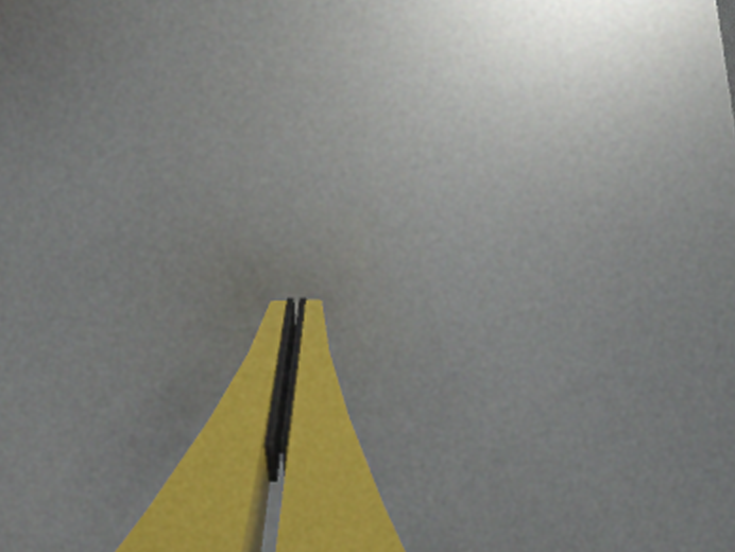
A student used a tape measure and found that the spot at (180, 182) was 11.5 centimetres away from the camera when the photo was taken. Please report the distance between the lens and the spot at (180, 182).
11.5 centimetres
